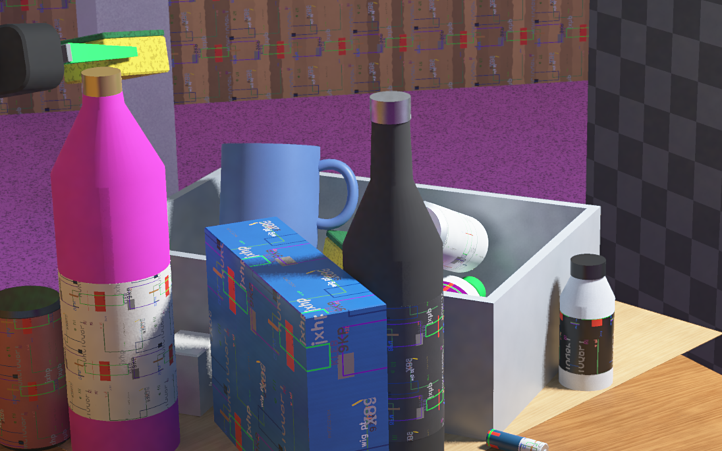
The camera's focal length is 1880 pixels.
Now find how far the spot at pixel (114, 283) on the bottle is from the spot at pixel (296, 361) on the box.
roughly 0.18 m
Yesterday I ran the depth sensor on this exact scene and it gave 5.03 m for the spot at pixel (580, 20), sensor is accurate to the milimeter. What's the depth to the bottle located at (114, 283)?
roughly 1.43 m
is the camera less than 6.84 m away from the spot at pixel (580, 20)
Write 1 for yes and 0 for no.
1
